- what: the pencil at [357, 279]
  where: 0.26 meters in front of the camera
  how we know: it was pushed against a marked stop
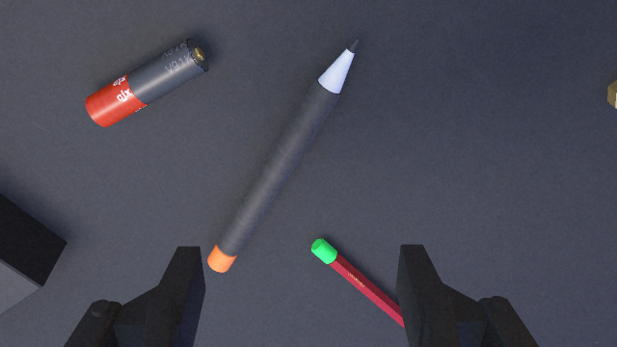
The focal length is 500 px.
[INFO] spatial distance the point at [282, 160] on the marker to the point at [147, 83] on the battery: 0.06 meters
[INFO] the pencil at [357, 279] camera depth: 0.26 meters
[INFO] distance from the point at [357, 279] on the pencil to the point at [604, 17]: 0.16 meters
